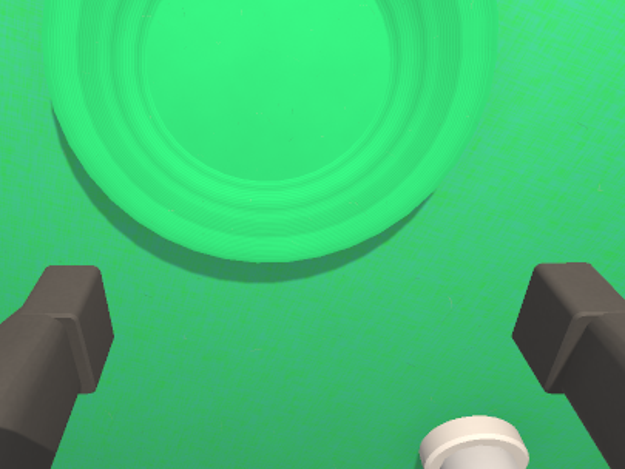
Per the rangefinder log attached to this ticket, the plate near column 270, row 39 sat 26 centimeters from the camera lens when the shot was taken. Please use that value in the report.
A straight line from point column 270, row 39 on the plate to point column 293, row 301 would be 18.9 centimeters long.
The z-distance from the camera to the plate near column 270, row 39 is 26 centimeters.
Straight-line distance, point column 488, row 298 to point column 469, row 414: 13 centimeters.
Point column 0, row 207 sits 30.5 centimeters from the camera.
